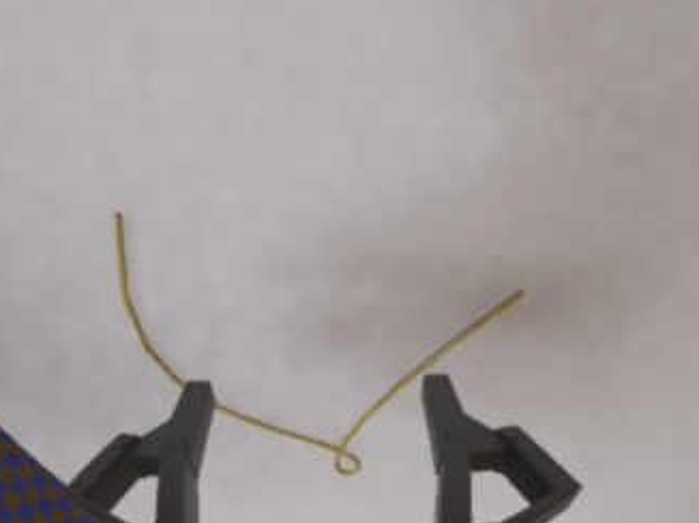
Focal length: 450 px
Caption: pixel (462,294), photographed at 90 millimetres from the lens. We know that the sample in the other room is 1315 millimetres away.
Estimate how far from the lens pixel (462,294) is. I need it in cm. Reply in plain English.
The depth is 9 centimetres.
